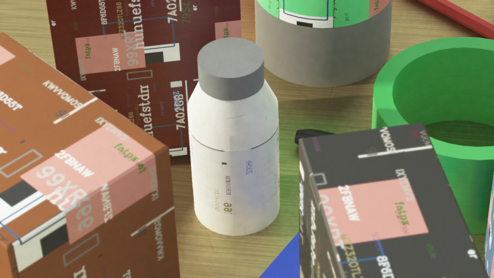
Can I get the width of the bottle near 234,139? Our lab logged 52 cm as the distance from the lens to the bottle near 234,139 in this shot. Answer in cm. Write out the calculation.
Depth ≈ 52.0 cm, as given
Opposite edges: (189, 137), (278, 135)
Size in the image = √((278 − 189)² + (137 − 135)²) = 89 px
Focal length ≈ 1340 px
Physical size = depth × size in the image ÷ focal length = 52.0 × 89 ÷ 1340 = 3.5 cm
